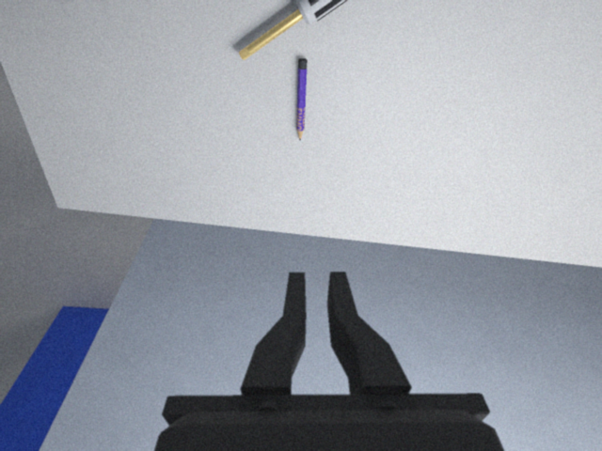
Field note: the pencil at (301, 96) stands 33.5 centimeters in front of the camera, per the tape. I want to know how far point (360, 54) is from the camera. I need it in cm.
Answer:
about 31.9 centimeters
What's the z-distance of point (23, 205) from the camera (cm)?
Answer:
about 137.3 centimeters
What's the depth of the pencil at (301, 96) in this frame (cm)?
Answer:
33.5 centimeters
